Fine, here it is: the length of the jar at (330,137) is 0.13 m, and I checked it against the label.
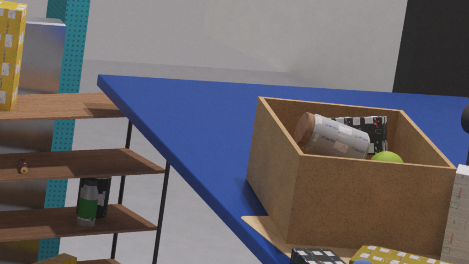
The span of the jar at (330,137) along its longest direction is 0.13 m.
